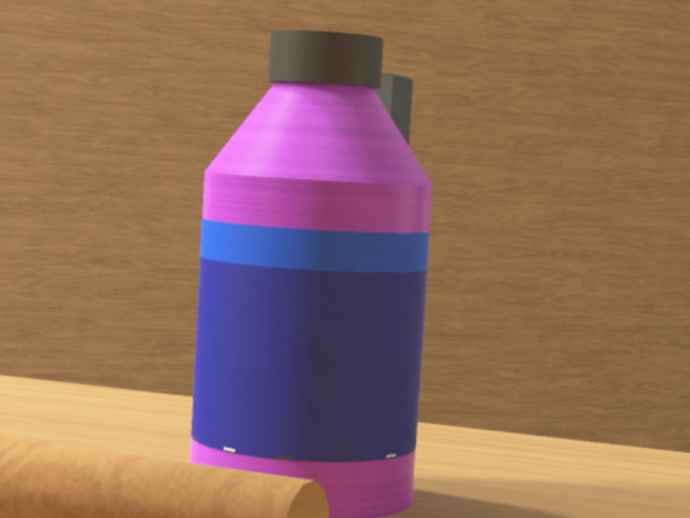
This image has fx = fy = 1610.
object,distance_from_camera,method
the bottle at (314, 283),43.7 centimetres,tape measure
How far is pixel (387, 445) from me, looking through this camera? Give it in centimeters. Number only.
45
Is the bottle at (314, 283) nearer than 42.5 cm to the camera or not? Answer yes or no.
no
